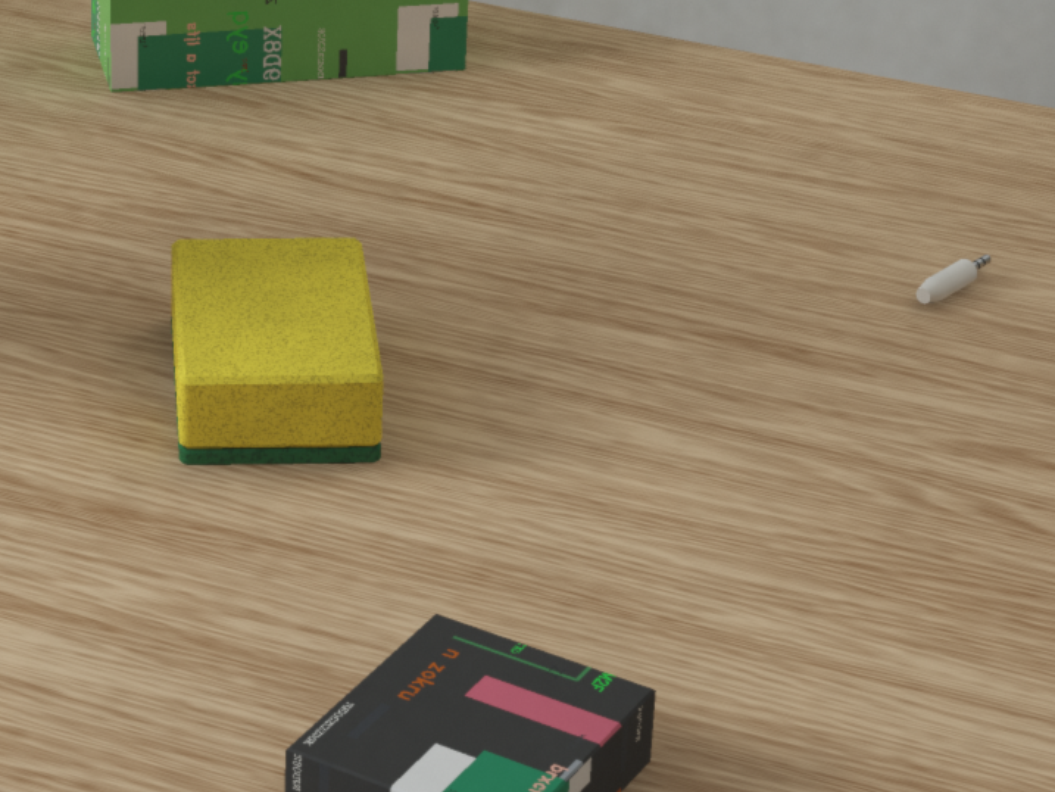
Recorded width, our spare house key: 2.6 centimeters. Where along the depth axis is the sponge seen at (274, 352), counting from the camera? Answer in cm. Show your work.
Physical span ≈ 6.9 cm
Edge pixels: (173, 352), (379, 350)
Span in pixels = √((379 - 173)² + (352 - 350)²) = 206 px
Focal length ≈ 3640 px
Distance = focal length · physical span / span in pixels = 3640 · 6.9 / 206 = 121.9 cm
